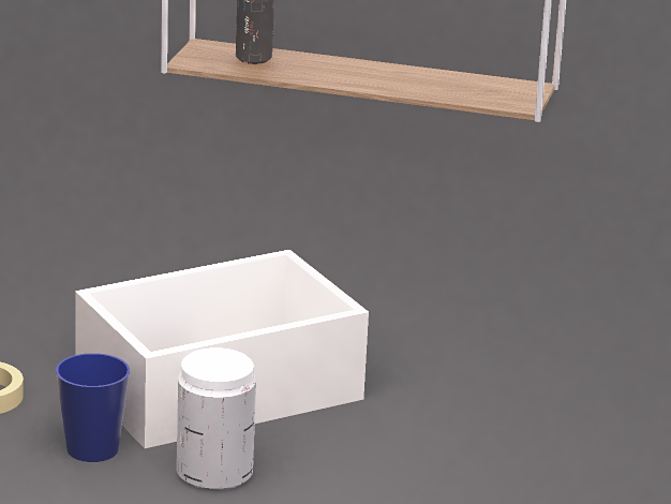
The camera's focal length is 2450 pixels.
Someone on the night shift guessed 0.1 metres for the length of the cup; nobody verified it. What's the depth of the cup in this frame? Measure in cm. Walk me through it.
Physical span: about 12.9 cm
Endpoints: (92, 353), (92, 461)
Apparent span = 461 - 353 = 108 px
Depth = focal length * physical span / apparent span = 2450 * 12.9 / 108 = 292.6 cm
